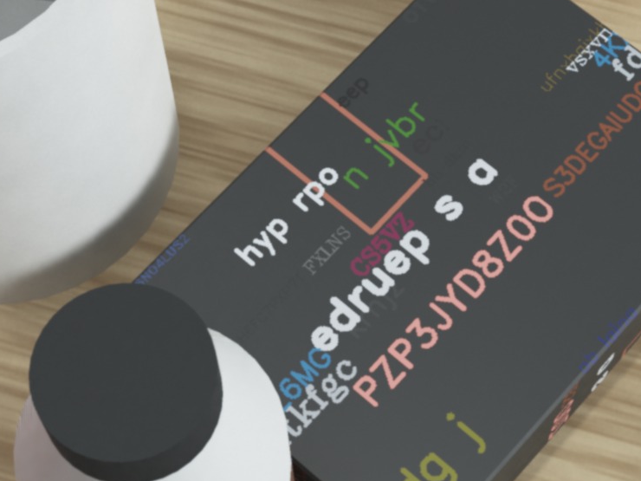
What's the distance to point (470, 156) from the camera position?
About 423 millimetres.
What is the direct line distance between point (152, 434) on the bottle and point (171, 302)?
About 22 millimetres.
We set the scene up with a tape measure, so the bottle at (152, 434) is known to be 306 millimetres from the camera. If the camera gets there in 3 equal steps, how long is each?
102 millimetres.
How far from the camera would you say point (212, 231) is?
About 440 millimetres.
